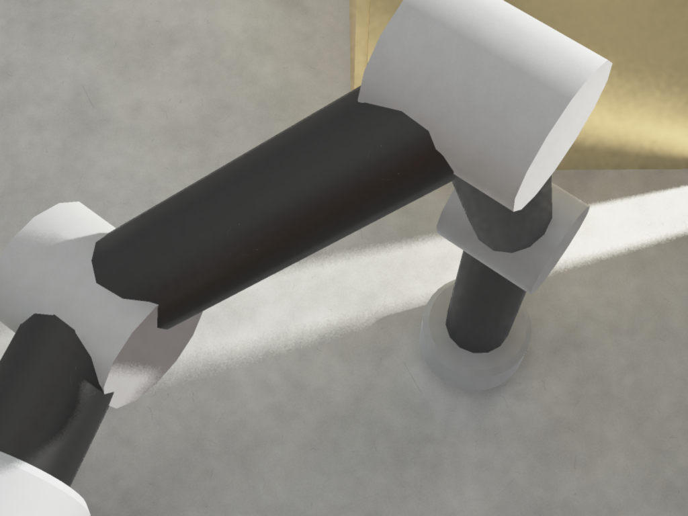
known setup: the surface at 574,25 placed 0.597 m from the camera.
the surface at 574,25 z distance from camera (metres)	0.597
